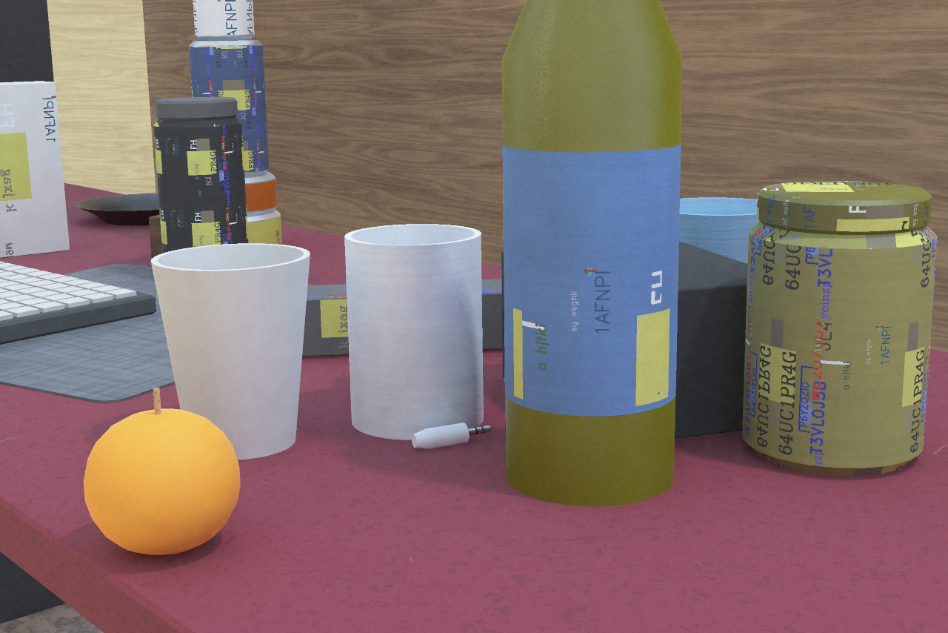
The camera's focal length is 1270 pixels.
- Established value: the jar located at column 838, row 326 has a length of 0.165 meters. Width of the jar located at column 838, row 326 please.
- The jar located at column 838, row 326 measures 0.097 meters across.
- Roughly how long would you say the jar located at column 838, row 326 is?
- The overall length of the jar located at column 838, row 326 works out to 0.165 meters.
